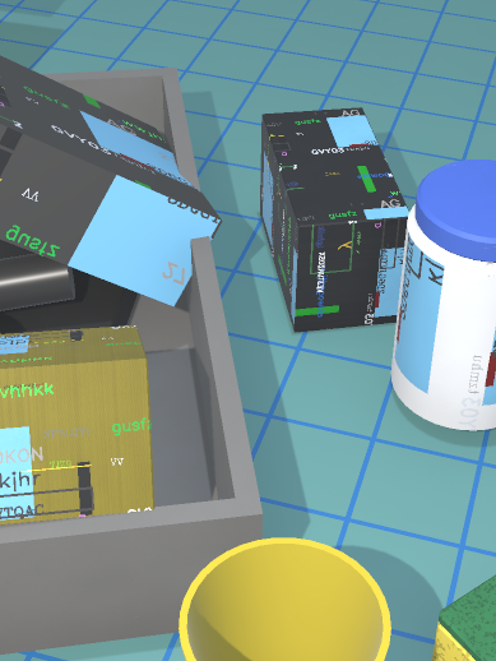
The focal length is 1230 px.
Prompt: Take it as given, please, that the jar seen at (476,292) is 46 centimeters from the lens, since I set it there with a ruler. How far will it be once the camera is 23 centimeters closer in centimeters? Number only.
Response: 23

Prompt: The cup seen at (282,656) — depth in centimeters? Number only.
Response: 40.2

